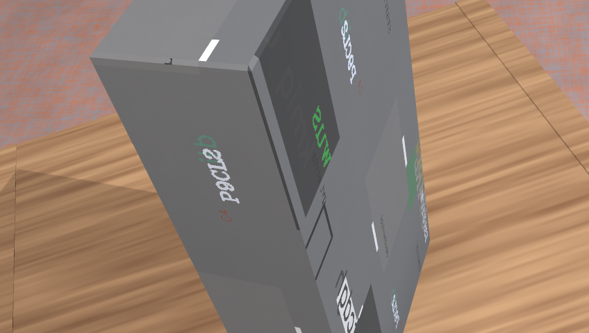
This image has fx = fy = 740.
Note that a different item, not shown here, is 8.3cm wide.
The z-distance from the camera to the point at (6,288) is 34cm.
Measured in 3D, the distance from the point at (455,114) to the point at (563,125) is 5cm.
